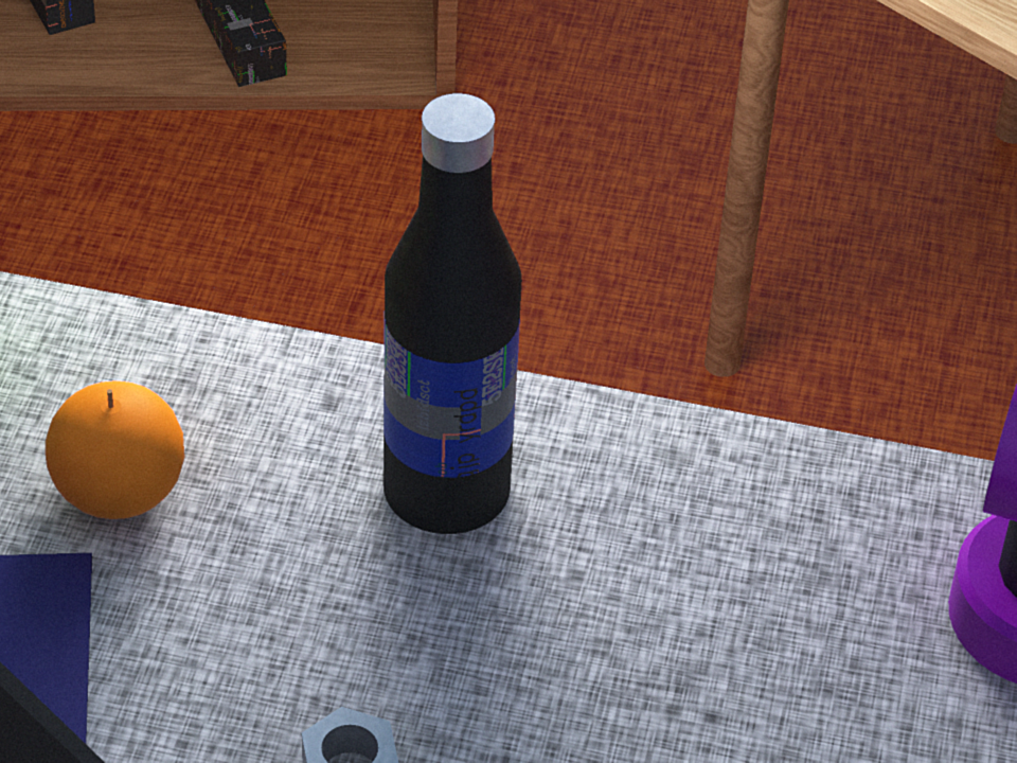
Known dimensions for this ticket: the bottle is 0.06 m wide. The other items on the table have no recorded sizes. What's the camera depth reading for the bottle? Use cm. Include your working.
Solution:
True size ≈ 6.0 cm (from the question)
Edge pixels: (385, 313), (520, 315)
Size in pixels = √((520 - 385)² + (315 - 313)²) = 135 px
Focal length ≈ 2980 px
Distance = focal length · true size / size in pixels = 2980 · 6.0 / 135 = 132.4 cm
